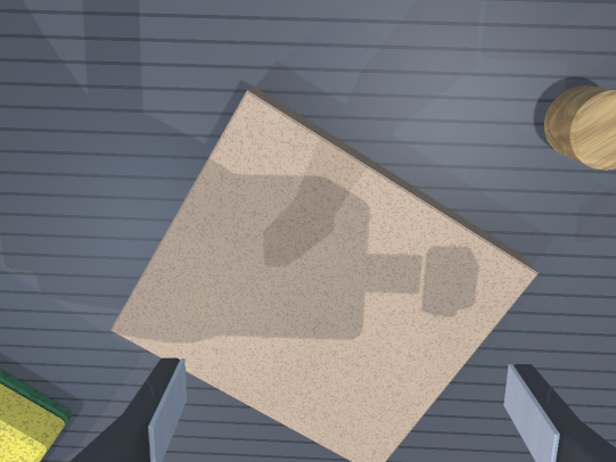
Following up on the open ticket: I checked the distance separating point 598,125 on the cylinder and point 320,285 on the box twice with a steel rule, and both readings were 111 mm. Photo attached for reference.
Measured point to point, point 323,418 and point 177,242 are 94 mm apart.
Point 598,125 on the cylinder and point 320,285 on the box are 111 mm apart.
